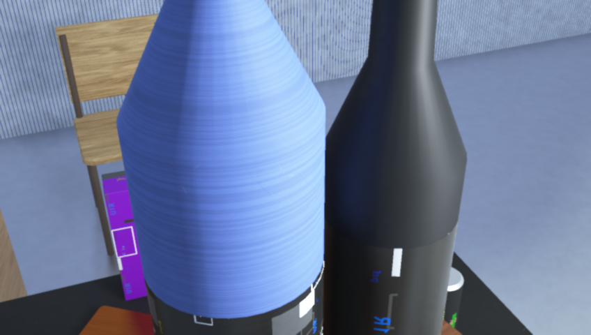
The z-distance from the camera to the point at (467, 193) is 290.1 centimetres.
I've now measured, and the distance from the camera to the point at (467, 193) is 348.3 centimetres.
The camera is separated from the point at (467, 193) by 348.3 centimetres.
